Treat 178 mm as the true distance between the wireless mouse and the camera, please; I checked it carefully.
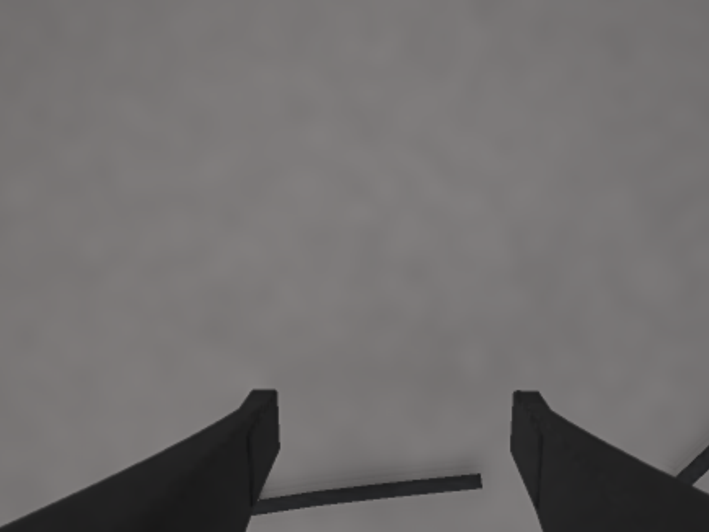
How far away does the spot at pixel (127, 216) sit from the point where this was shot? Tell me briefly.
Roughly 149 mm.

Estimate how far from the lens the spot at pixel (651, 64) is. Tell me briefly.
Maybe 127 mm.

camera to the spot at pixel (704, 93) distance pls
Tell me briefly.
126 mm or so.

